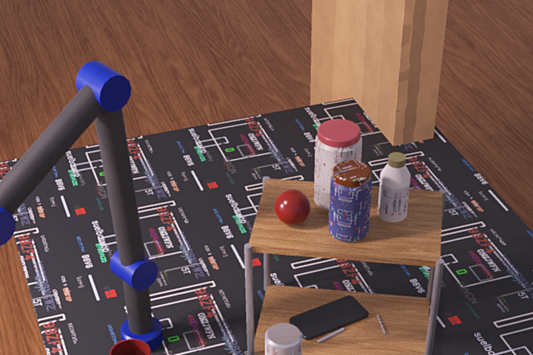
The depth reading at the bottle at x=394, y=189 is 179 centimetres.
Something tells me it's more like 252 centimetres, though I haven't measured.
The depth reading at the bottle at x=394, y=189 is 179 centimetres.
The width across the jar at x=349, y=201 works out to 7 centimetres.
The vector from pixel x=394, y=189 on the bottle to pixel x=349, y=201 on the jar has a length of 11 centimetres.
